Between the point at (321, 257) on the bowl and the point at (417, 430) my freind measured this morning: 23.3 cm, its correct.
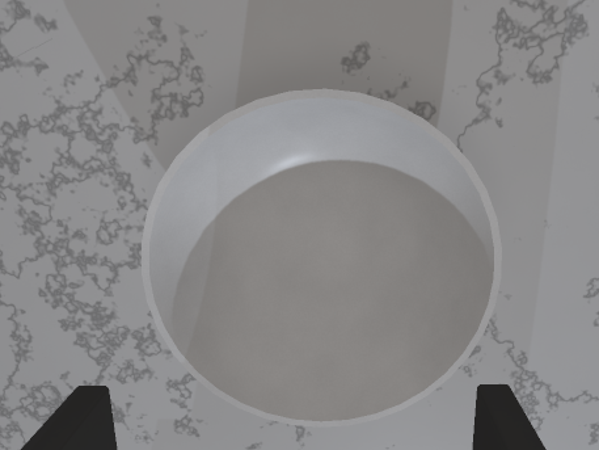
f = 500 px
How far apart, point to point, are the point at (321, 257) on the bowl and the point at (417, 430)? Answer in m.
0.233 metres
